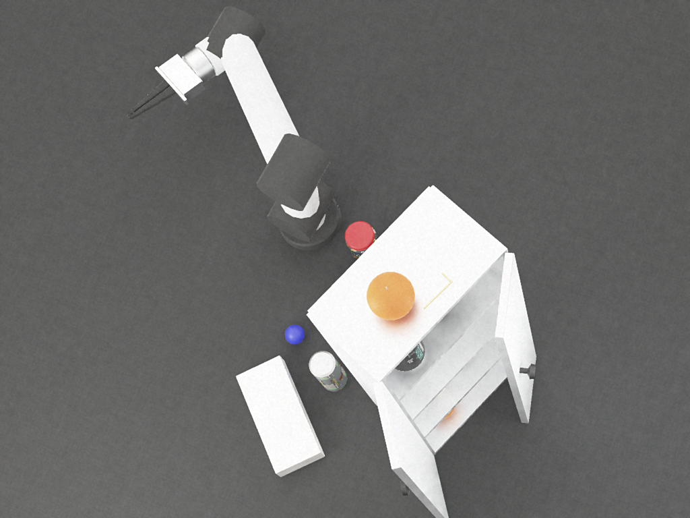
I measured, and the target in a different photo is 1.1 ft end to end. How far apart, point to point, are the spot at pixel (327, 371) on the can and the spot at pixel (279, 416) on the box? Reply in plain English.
That's roughly 0.5 ft.

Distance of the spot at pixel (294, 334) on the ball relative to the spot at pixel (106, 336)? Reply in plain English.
approx 1.4 ft

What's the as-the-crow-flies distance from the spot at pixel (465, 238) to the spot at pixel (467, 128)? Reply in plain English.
Just about 2.7 ft.

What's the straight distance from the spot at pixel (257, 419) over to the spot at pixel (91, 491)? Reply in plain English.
~1.3 ft

